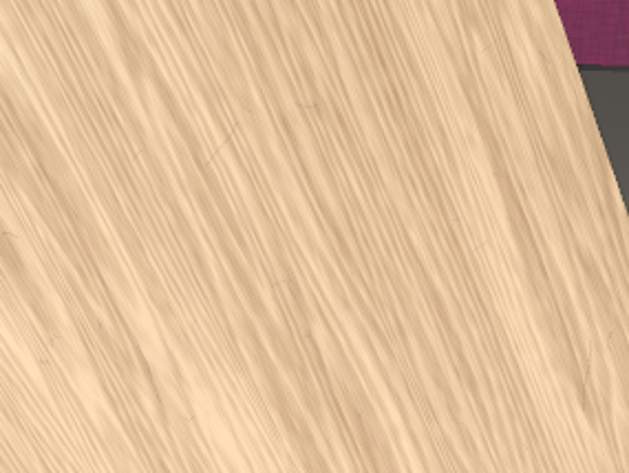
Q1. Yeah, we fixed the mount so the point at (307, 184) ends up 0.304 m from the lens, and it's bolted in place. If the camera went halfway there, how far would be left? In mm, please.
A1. 152 mm.

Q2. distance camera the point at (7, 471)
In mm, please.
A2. About 326 mm.

